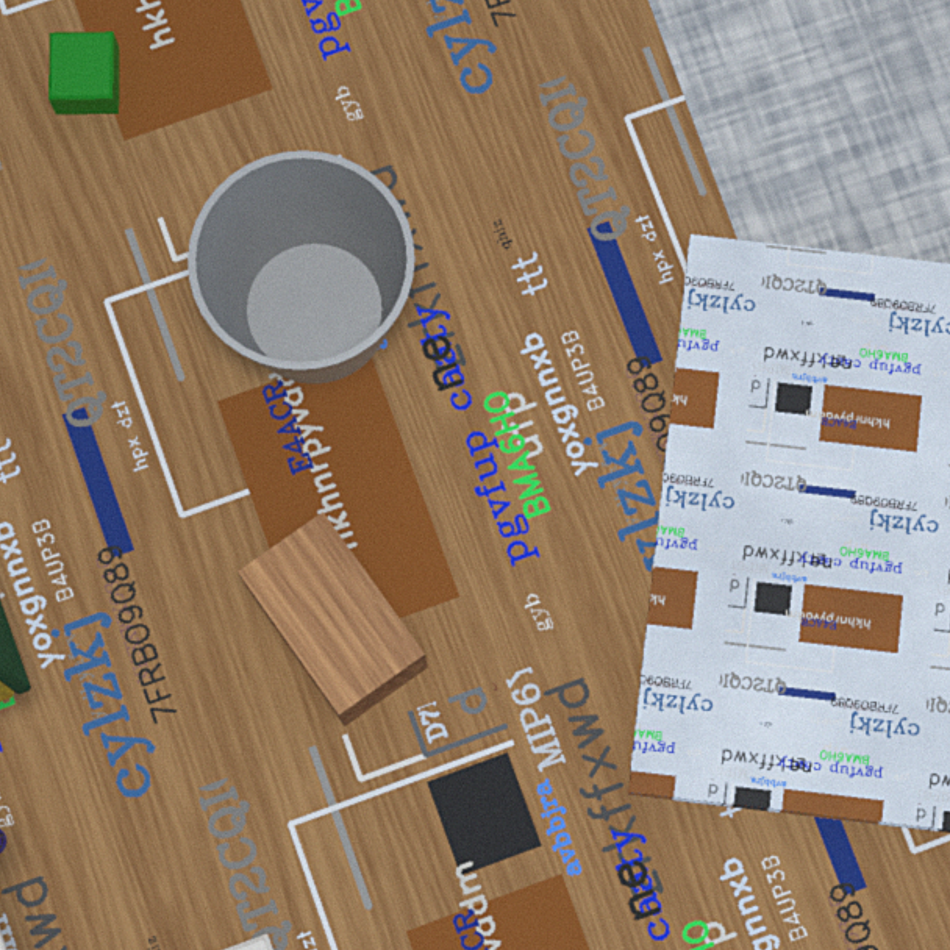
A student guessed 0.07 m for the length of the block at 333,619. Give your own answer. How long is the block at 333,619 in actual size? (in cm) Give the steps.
Distance from the camera ≈ 120.4 cm
Endpoints: (280, 543), (387, 694)
Span in pixels = √((387 - 280)² + (694 - 543)²) = 185 px
Focal length ≈ 3080 px
Real span = distance from the camera · span in pixels / focal length = 120.4 · 185 / 3080 = 7.2 cm
